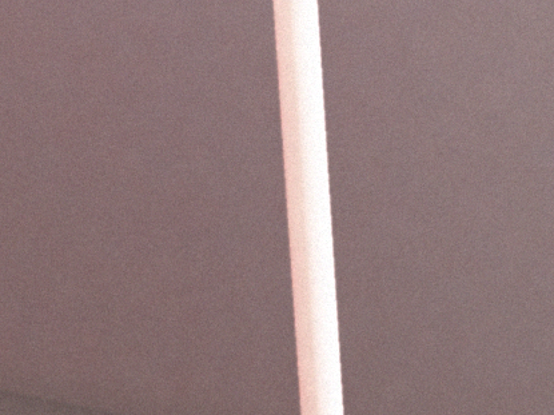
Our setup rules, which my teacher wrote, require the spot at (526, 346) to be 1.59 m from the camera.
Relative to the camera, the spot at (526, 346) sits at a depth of 1.39 m.
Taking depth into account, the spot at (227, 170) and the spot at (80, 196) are 0.05 m apart.
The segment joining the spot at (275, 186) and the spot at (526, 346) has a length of 0.09 m.
